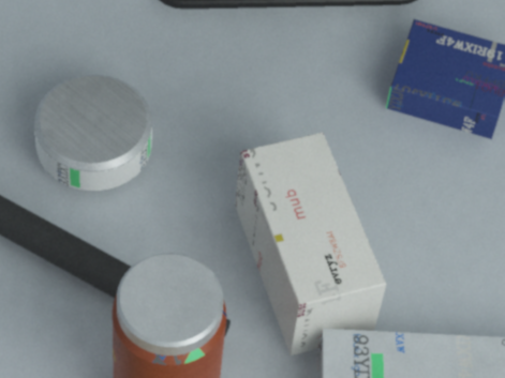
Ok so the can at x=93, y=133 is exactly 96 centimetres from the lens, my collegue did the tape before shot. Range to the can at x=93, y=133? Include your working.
Depth ≈ 96.0 cm (given)
Answer: 96.0 cm
